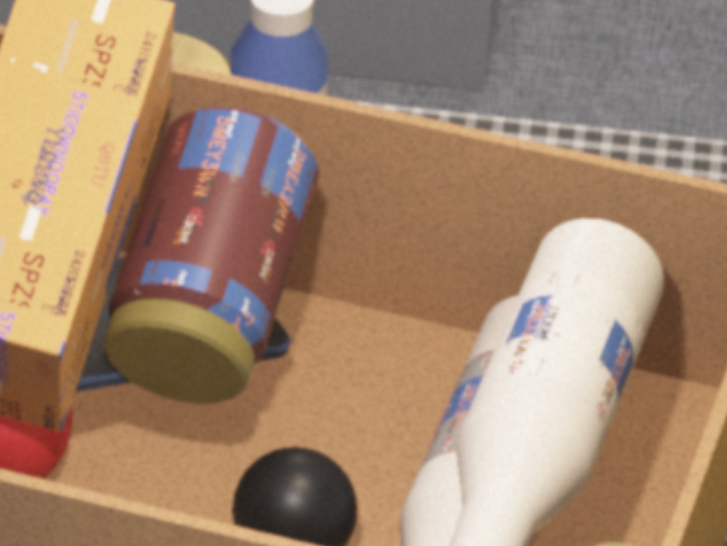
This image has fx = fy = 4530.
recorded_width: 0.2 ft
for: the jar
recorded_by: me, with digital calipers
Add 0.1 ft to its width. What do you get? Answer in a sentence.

That comes to 0.3 ft.

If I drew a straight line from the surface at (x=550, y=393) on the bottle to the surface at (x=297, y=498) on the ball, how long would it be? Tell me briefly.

Straight line: 0.4 ft.

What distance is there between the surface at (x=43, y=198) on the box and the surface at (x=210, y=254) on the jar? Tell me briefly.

0.3 ft

